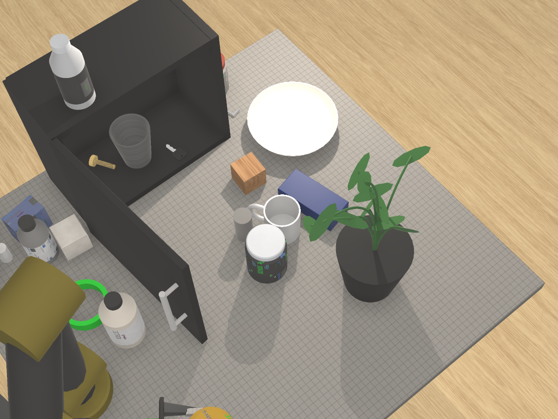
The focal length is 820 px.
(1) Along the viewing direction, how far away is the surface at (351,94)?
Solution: about 9.5ft
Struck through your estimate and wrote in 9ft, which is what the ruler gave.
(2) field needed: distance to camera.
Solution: 9ft
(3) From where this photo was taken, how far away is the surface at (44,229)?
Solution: about 4.8ft
